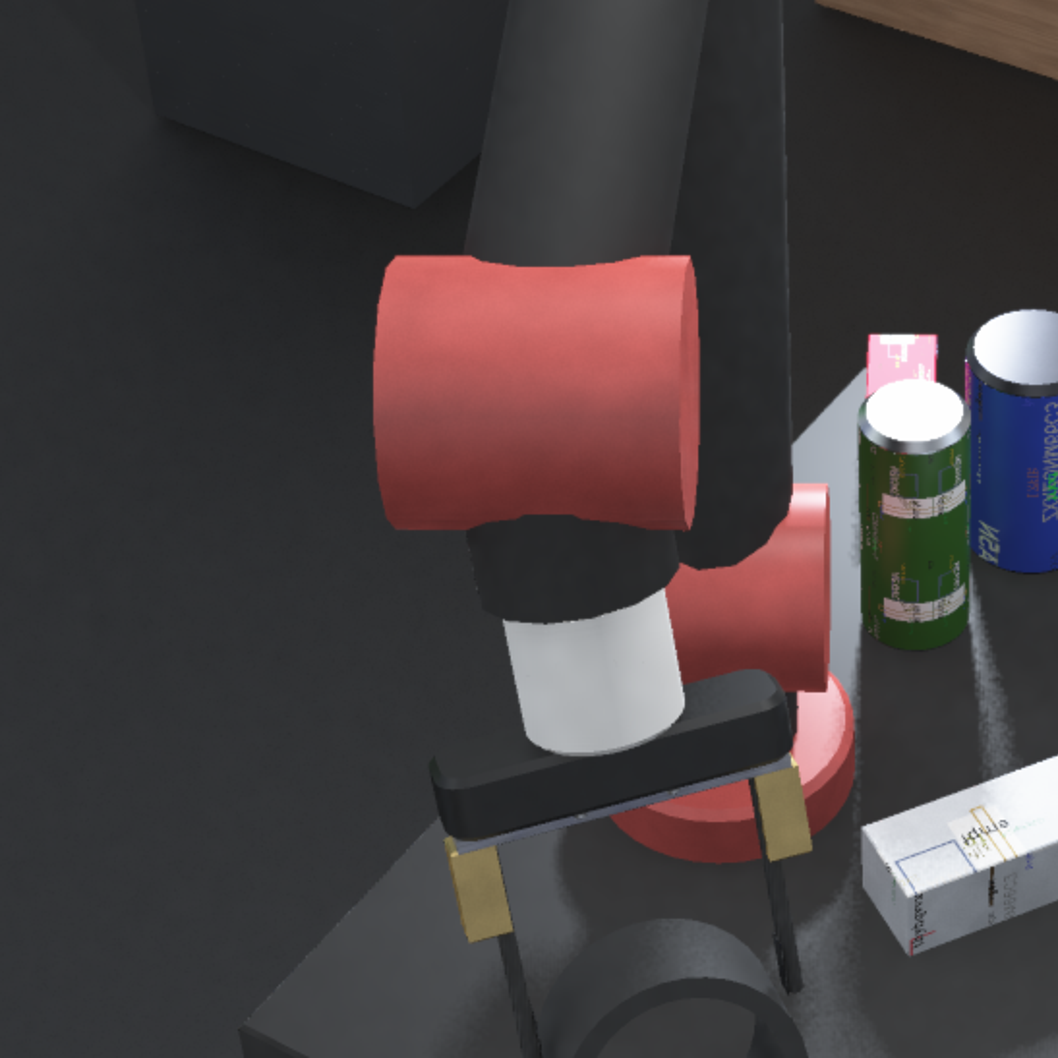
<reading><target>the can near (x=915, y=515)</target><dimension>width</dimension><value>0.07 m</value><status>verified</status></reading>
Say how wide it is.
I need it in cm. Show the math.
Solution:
Physical size: about 7.0 cm (from the question)
Answer: 7.0 cm
